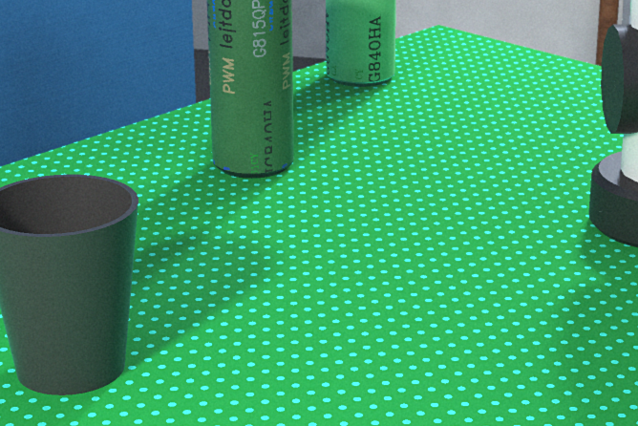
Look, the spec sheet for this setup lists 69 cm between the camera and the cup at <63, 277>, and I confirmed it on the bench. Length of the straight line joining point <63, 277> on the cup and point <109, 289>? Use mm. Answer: 25 mm
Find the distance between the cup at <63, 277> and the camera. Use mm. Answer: 690 mm
